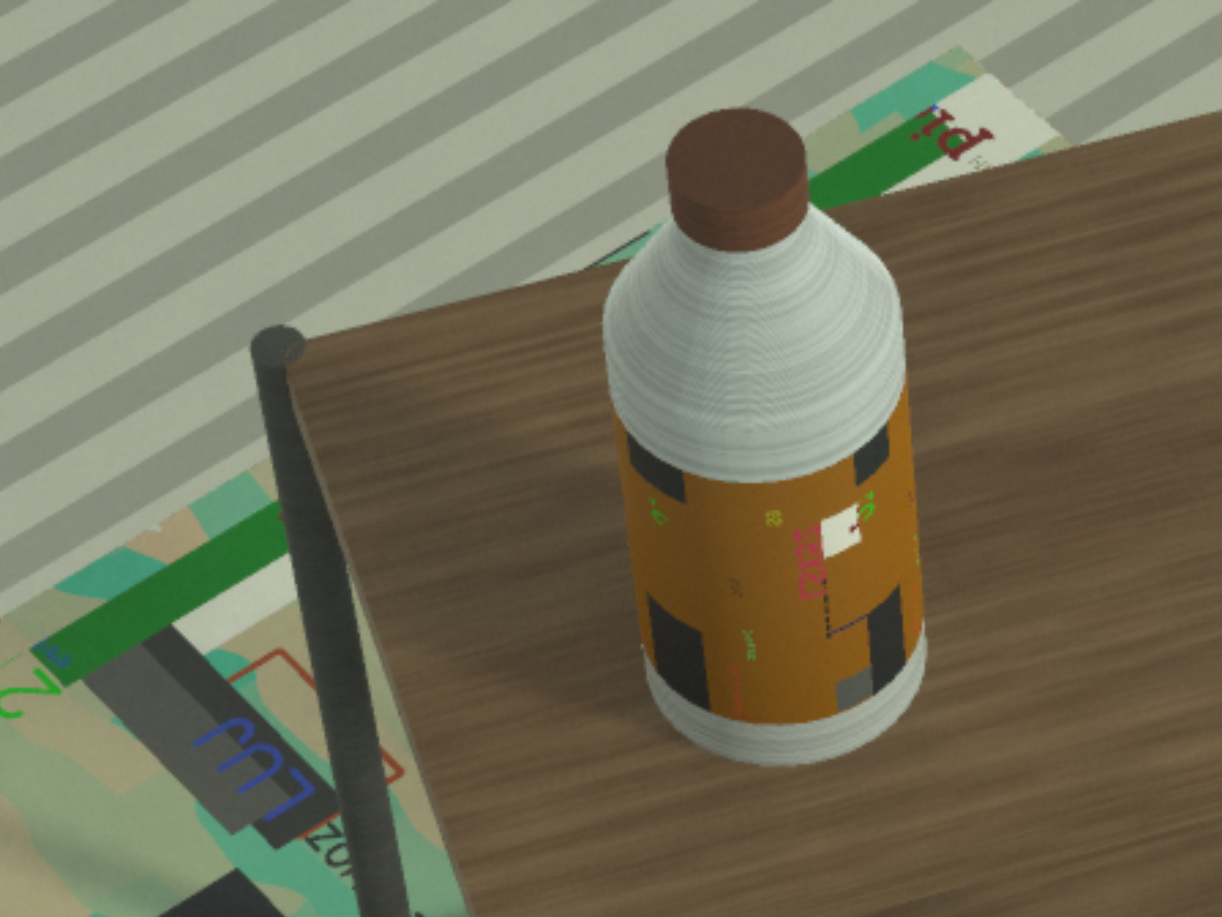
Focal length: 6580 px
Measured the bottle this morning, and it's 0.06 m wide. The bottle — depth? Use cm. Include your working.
Real size ≈ 6.0 cm (your figure)
Edges: (618, 449), (909, 424)
Apparent size = √((909 - 618)² + (449 - 424)²) = 292 px
Distance from the camera = focal length · real size / apparent size = 6580 · 6.0 / 292 = 135.2 cm
